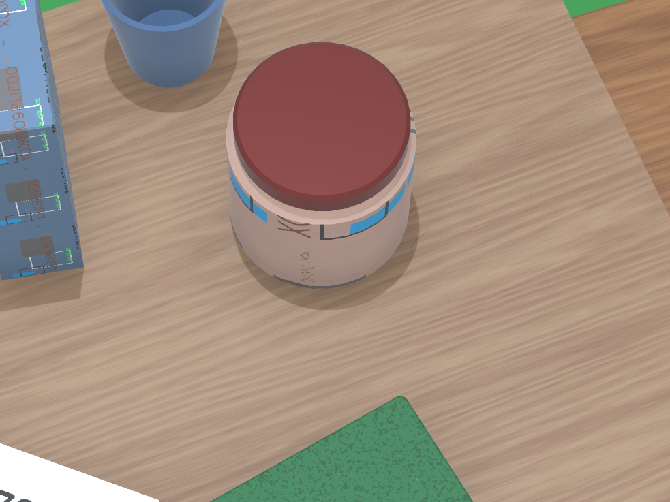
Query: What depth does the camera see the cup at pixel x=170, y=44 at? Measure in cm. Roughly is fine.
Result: 114
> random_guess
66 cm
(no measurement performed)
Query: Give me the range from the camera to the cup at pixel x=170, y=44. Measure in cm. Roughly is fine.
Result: 114
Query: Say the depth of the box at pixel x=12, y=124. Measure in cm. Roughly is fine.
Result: 101
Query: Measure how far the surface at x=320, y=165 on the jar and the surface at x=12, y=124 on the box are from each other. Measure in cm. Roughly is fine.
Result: 14
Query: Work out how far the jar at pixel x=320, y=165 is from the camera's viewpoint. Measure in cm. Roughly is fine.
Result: 107
